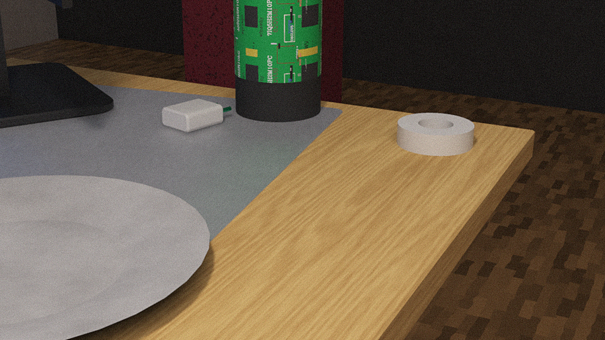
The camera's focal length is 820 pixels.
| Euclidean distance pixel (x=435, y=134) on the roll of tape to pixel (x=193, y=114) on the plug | 0.227m |
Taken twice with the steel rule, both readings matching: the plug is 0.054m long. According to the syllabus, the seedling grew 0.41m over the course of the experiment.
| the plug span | 0.054m |
